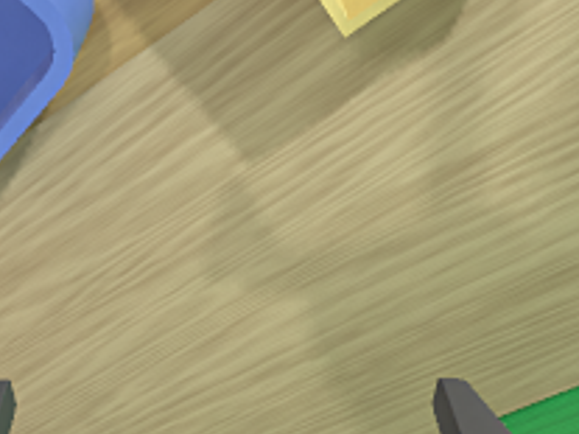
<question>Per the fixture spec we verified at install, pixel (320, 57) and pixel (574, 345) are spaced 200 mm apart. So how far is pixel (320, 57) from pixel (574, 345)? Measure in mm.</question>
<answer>200</answer>
